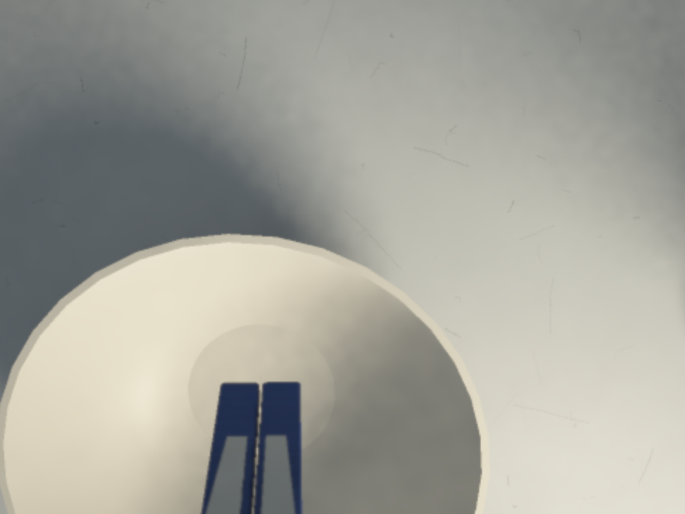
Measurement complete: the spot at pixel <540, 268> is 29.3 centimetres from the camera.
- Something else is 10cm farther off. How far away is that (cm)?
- 39.3cm.
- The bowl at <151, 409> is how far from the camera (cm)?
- About 28.4cm.
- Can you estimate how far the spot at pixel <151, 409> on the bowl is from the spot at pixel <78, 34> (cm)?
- About 21.6cm.
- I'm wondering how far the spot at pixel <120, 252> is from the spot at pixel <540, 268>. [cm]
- About 24.8cm.
